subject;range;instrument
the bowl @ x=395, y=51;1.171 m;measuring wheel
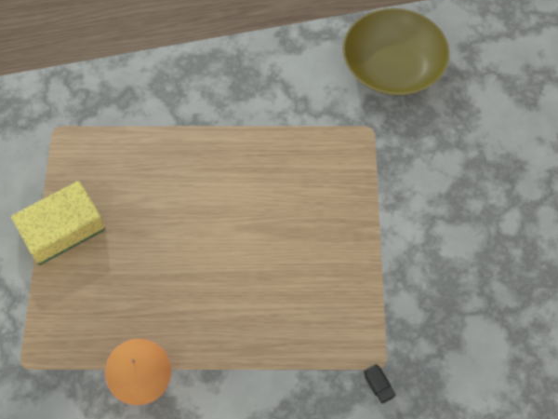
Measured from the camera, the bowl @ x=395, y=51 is 1.171 m away.
